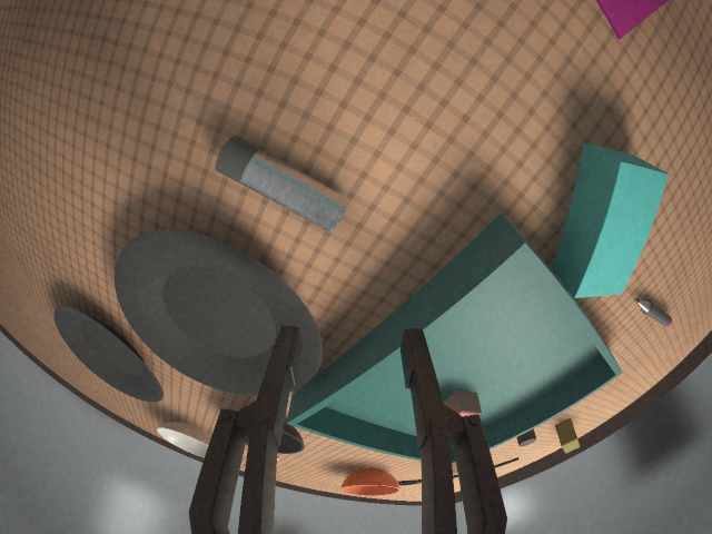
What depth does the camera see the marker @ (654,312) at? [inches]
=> 7.3 inches.
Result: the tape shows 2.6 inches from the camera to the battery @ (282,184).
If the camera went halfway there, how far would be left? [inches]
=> 1.3 inches.
